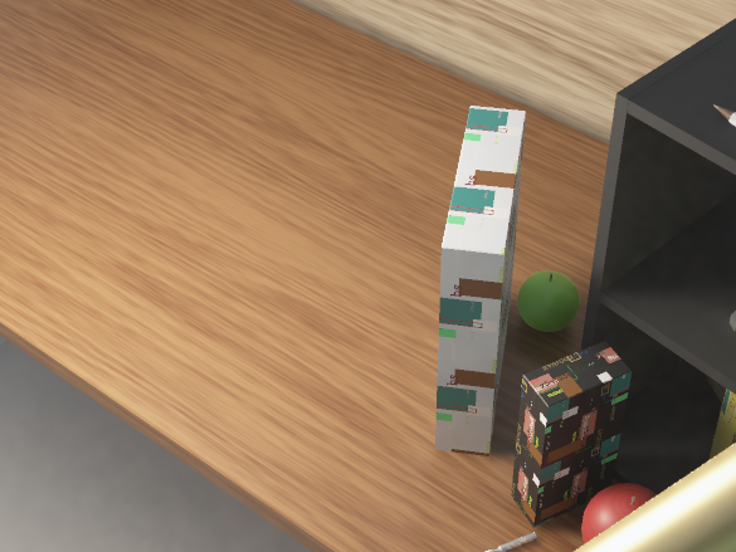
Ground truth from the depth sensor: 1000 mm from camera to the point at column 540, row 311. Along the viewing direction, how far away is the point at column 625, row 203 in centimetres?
79

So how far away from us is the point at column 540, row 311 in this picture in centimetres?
100

